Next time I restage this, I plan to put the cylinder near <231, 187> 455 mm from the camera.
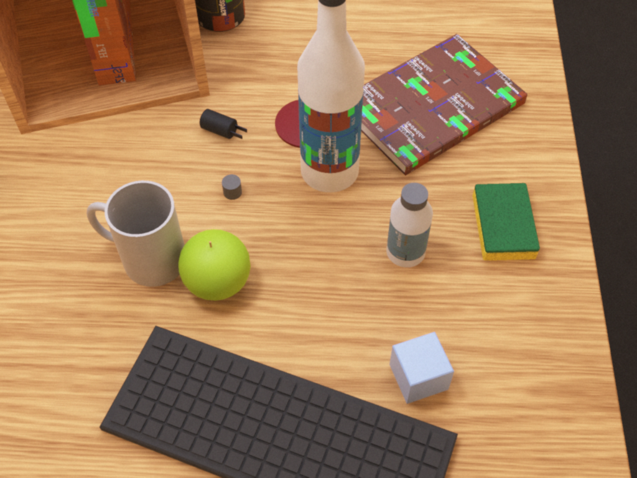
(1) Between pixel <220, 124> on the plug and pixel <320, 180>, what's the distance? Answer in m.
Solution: 0.16
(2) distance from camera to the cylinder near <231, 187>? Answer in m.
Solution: 1.057
